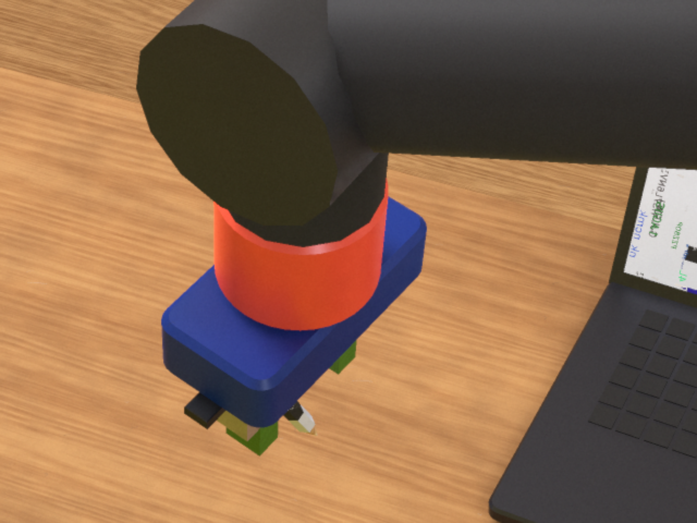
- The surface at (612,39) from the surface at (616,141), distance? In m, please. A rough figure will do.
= 0.03
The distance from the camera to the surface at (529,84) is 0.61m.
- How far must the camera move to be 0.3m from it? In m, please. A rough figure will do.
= 0.31
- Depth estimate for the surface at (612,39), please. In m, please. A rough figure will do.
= 0.59
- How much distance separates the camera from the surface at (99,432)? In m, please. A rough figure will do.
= 1.26
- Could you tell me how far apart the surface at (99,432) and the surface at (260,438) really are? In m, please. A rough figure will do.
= 0.43
